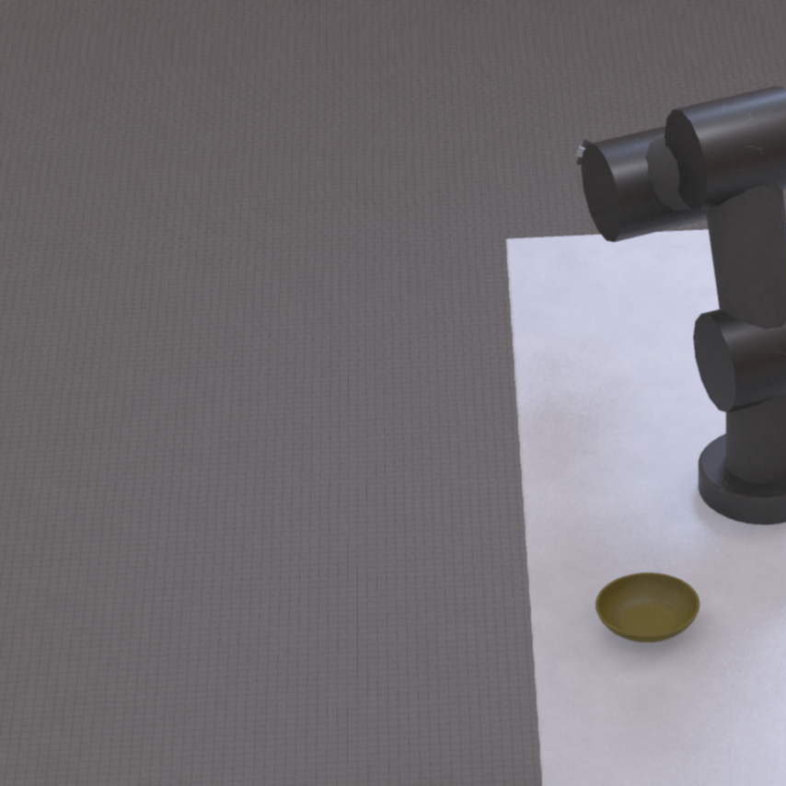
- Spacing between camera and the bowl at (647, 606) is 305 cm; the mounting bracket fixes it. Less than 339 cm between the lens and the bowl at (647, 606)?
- yes
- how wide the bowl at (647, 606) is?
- 9 cm wide.
